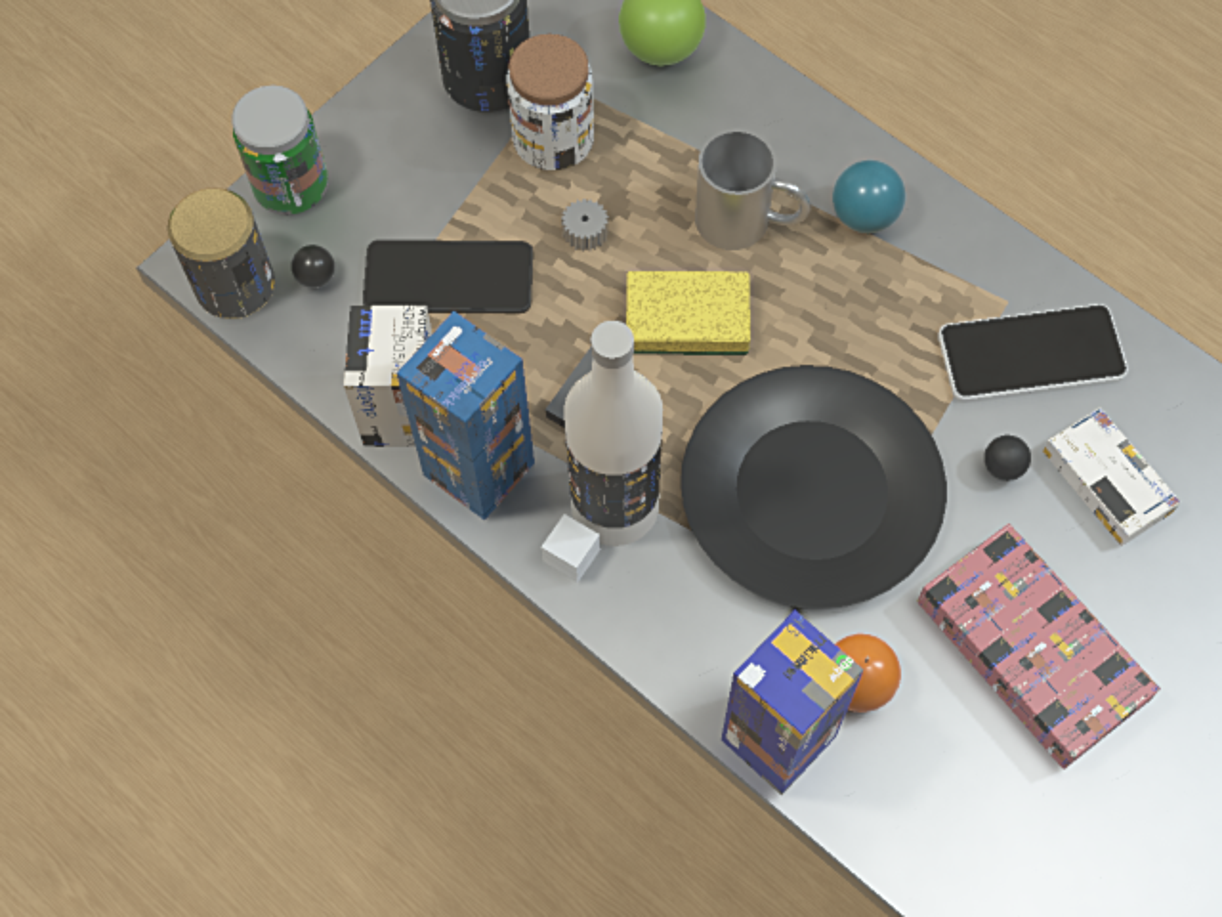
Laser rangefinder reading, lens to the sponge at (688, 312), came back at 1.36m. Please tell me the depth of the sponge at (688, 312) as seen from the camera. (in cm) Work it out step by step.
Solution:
Depth ≈ 136.0 cm (your figure)
Answer: 136.0 cm
